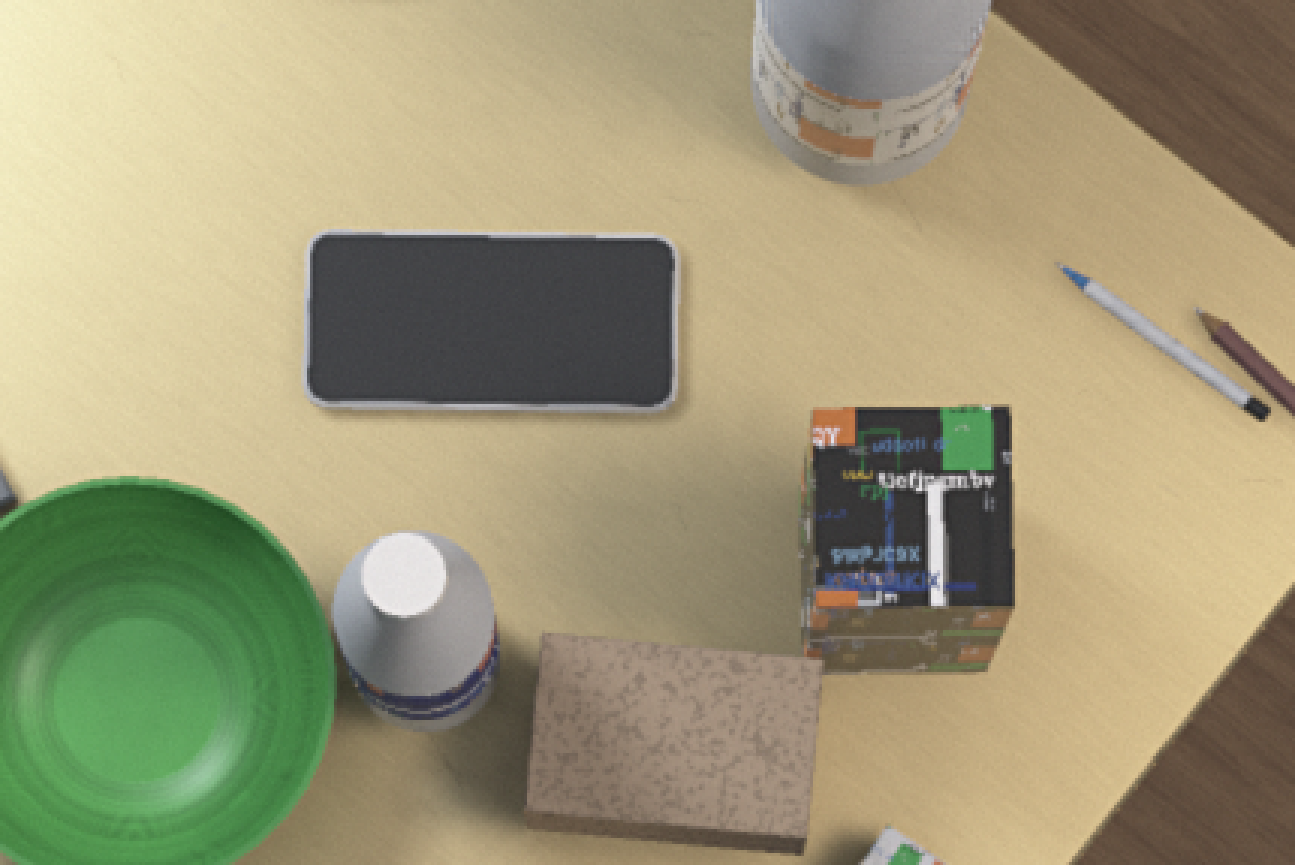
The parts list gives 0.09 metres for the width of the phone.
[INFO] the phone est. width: 0.09 metres
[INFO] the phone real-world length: 0.19 metres
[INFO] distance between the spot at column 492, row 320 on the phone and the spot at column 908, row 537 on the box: 0.34 metres
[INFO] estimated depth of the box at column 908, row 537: 2.87 metres
